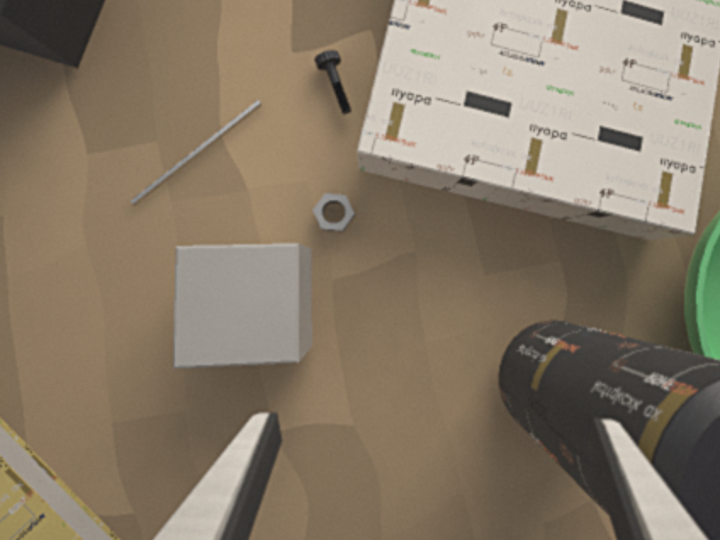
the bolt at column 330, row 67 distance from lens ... 226 mm
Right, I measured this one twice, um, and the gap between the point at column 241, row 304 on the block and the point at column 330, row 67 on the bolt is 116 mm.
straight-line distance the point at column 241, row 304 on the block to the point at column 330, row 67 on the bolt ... 116 mm
